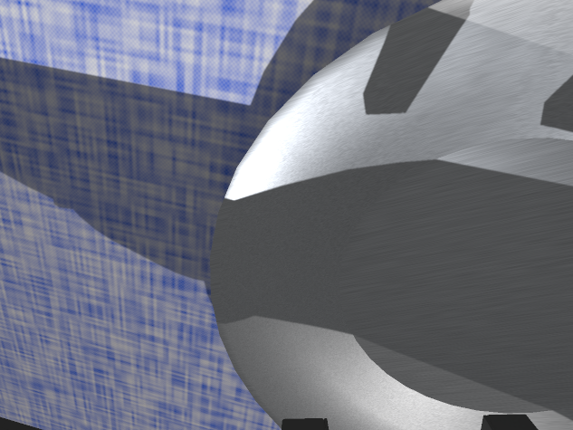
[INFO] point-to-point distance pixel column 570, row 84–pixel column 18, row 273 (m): 0.22
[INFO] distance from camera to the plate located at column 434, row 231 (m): 0.147
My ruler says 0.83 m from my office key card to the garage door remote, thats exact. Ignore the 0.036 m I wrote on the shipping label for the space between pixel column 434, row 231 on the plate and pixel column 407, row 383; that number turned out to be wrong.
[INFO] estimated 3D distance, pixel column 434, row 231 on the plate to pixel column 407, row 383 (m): 0.07
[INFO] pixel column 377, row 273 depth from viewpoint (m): 0.16
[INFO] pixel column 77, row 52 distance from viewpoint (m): 0.148
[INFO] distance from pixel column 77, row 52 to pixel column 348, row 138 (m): 0.093
